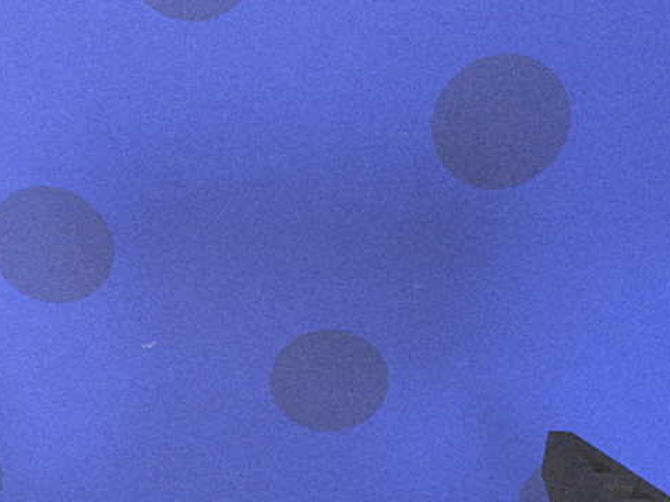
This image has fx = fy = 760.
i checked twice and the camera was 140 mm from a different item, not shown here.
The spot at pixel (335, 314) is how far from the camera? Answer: 123 mm
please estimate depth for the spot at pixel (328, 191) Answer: 115 mm
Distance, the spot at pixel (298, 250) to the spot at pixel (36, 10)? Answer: 51 mm
